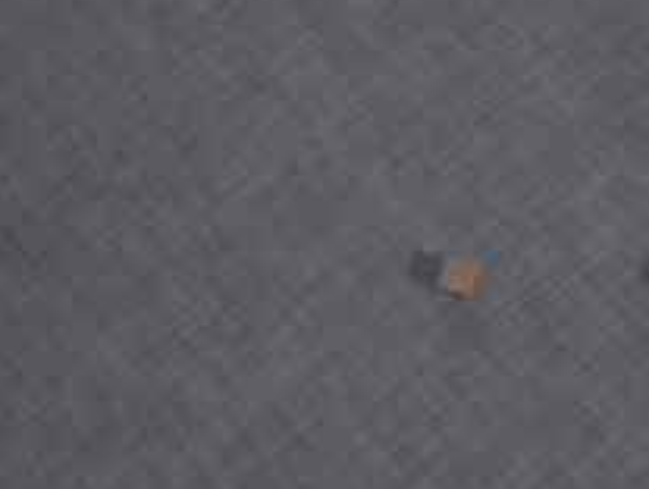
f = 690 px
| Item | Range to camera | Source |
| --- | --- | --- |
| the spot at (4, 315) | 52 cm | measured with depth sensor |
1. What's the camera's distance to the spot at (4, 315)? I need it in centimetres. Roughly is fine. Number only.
52
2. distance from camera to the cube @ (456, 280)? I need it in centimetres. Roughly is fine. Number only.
43
